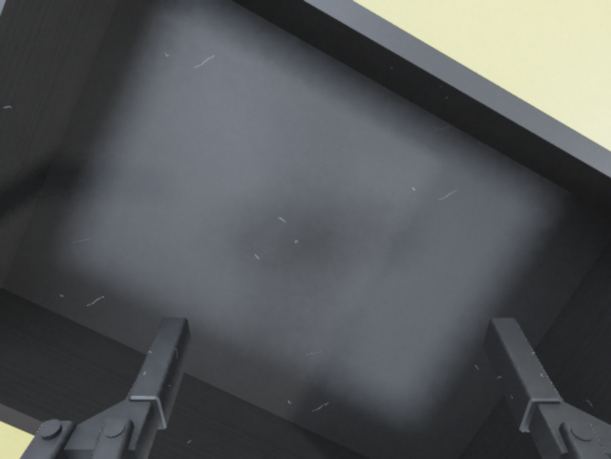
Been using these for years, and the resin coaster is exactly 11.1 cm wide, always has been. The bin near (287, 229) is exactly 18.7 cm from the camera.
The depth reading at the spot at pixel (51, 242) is 18.8 cm.
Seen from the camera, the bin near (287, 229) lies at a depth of 18.7 cm.
